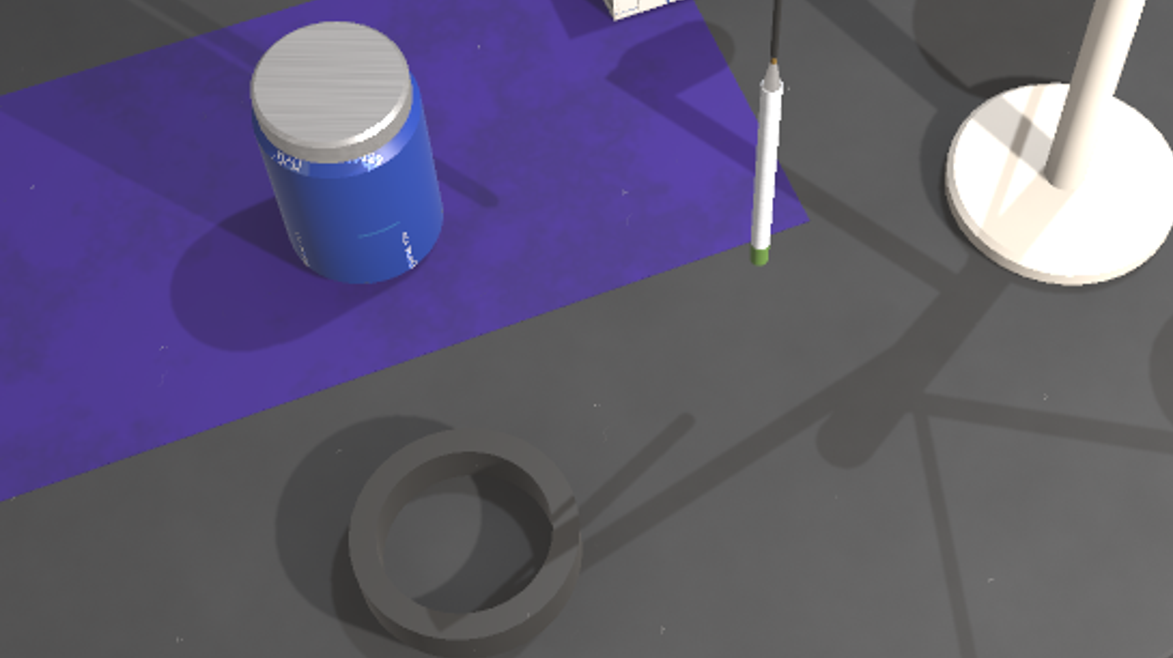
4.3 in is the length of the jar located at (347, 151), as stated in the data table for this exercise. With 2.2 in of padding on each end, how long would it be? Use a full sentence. That would be 8.7 in.
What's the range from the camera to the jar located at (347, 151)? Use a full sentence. Measured from the camera, the jar located at (347, 151) is 27.3 in away.
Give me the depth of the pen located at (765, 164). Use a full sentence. The pen located at (765, 164) is at a depth of 24.9 in.
